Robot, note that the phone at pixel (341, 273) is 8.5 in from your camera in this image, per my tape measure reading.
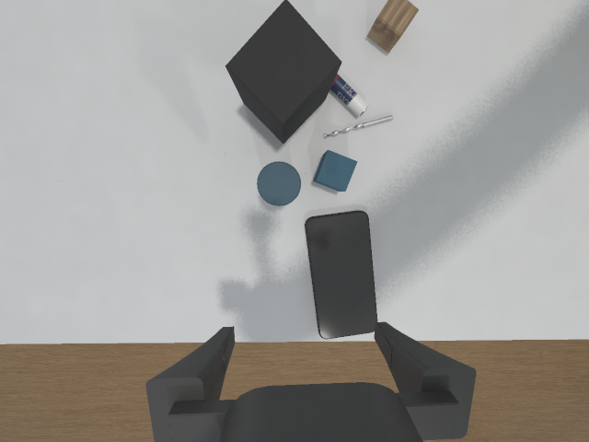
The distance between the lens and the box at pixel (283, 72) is 5.4 in.
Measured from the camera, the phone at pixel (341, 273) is 8.5 in away.
